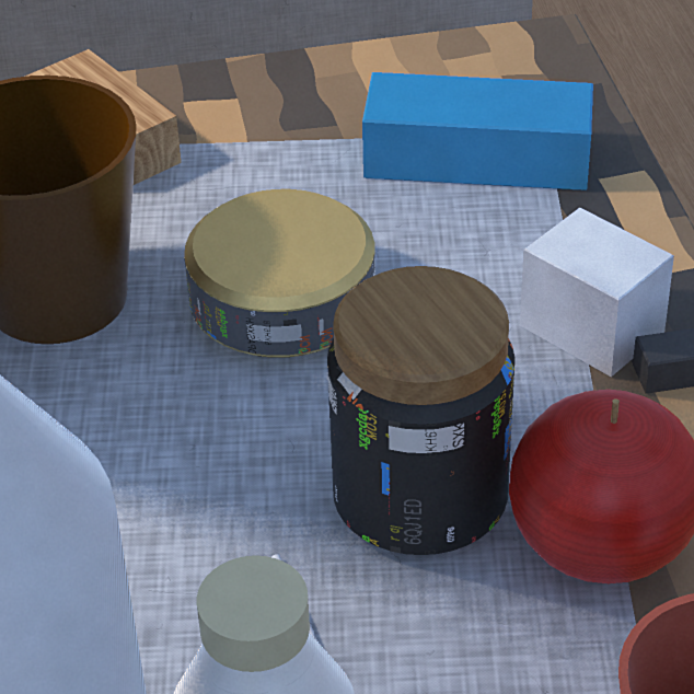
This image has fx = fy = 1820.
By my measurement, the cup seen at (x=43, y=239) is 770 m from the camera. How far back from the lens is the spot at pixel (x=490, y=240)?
866 mm

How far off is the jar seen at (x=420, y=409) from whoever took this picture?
664 mm

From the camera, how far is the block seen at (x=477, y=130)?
876 mm

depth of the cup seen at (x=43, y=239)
It looks closer to 767 mm, so I'd double-check that 770 m.

